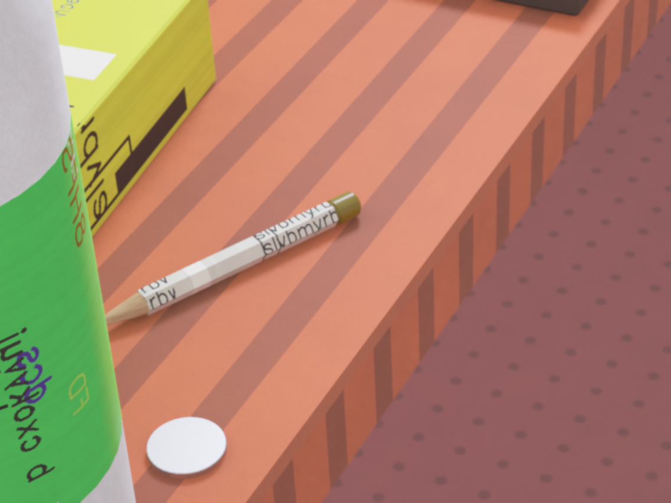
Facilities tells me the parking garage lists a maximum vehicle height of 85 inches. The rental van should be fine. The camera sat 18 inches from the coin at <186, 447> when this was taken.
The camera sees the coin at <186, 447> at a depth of 18 inches.
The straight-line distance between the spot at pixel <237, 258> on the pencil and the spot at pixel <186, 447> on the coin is 3 inches.
